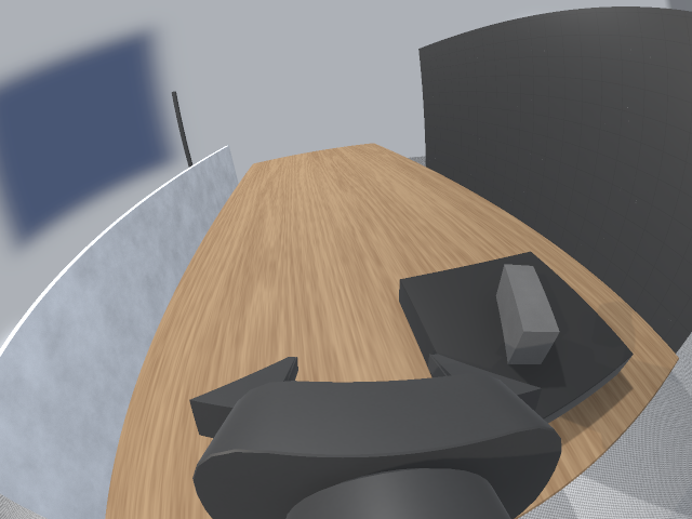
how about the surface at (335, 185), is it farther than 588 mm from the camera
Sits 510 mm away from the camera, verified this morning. nope
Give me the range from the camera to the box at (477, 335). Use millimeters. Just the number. 147
